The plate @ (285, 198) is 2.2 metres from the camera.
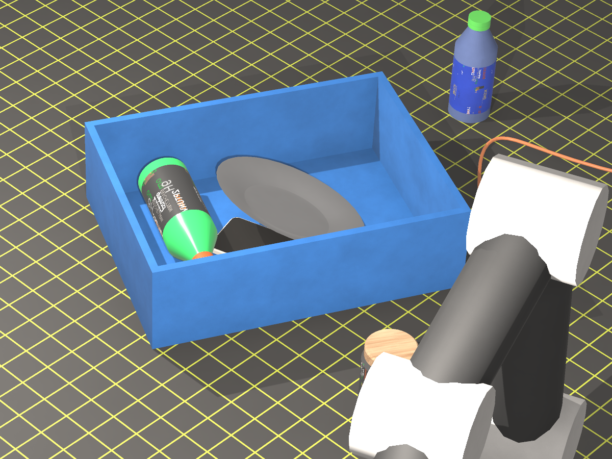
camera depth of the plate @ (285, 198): 2.2 metres
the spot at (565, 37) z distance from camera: 2.48 metres
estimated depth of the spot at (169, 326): 2.04 metres
